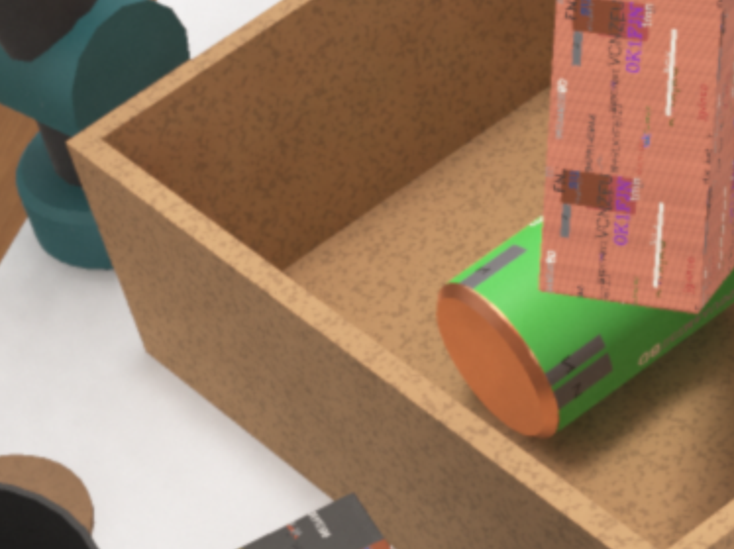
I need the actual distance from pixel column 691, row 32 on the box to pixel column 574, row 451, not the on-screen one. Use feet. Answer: about 0.9 feet
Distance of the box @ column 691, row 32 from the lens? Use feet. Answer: about 4.5 feet
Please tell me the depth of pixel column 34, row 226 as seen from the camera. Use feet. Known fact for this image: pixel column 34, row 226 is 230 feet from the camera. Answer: About 5.7 feet, going by the photo. Is 230 feet a typo?
